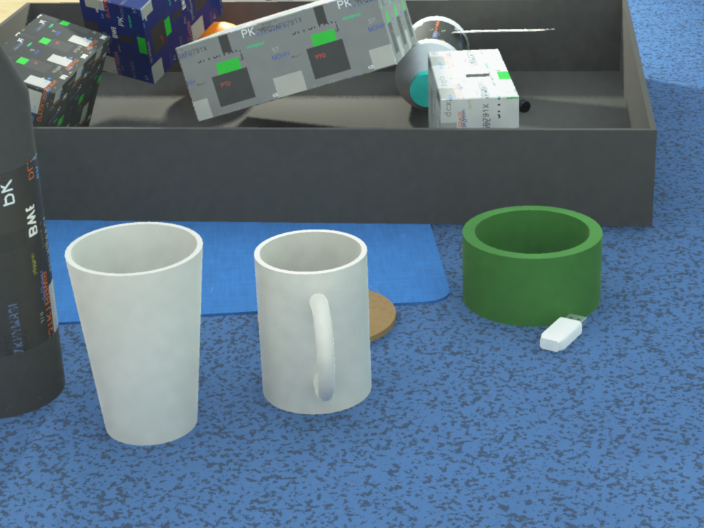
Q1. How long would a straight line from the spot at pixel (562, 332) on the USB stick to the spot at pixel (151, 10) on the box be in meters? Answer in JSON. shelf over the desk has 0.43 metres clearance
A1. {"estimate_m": 0.558}

